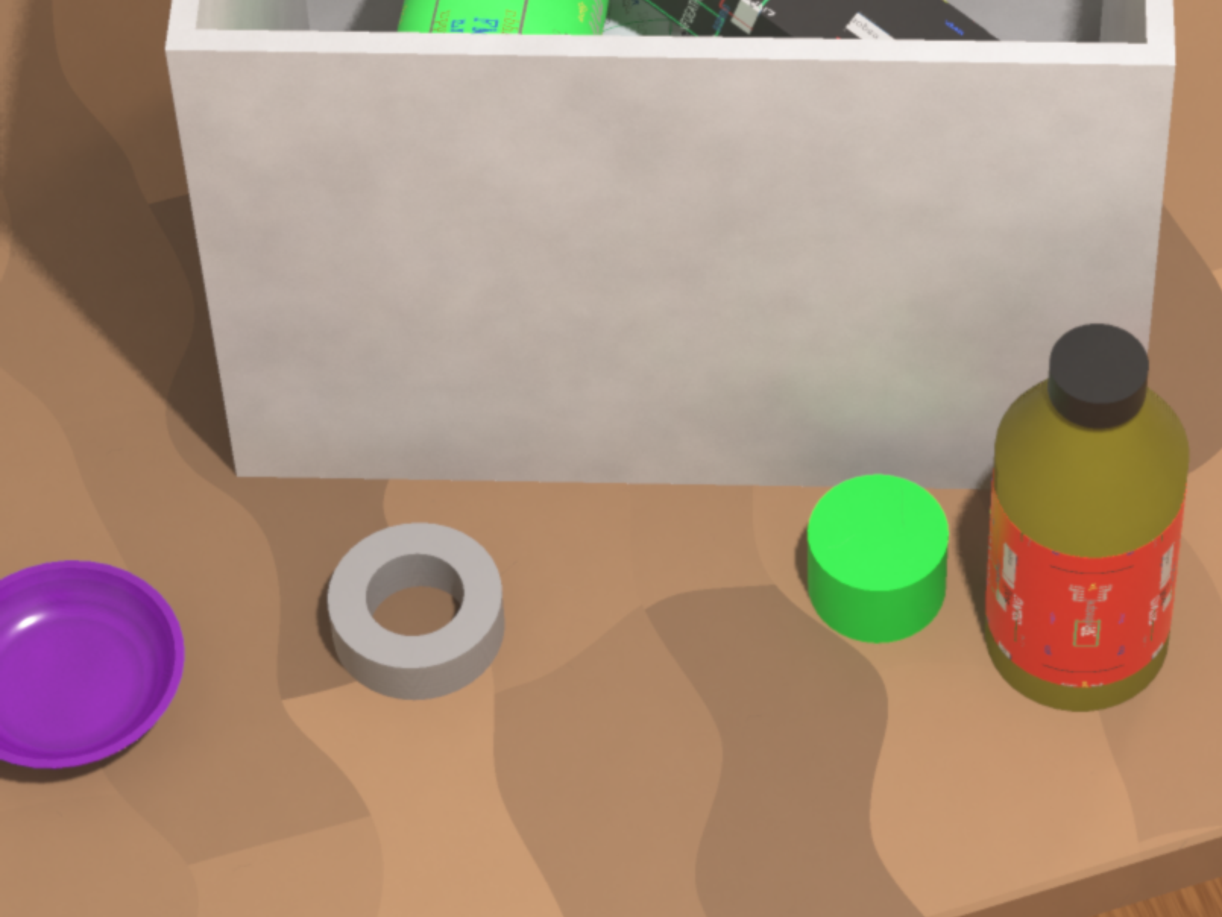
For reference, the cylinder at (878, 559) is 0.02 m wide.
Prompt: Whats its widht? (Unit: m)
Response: 0.02

